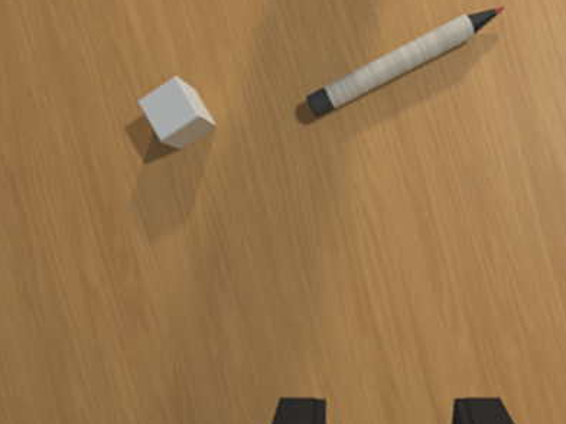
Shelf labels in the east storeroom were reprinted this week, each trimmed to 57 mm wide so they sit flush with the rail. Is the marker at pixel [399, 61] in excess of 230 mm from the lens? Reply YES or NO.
YES.
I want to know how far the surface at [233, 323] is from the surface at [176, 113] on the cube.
Approx. 139 mm.
